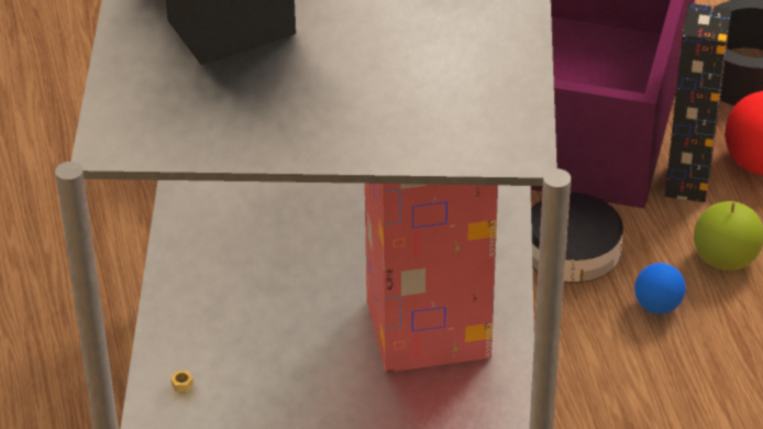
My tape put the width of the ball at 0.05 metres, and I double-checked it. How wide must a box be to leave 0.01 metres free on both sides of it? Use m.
0.07 metres
